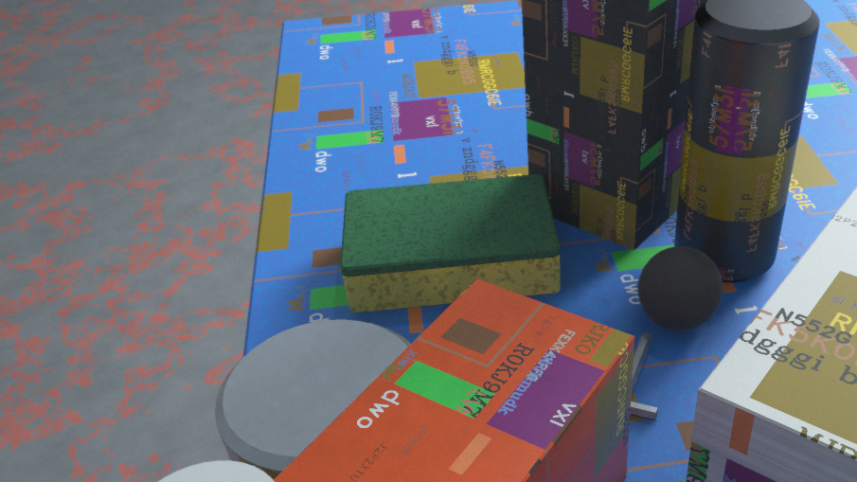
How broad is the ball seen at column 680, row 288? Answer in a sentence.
I'd estimate 1.5 inches.
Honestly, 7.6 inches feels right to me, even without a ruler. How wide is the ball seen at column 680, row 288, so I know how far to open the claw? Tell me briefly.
Around 1.5 inches across.
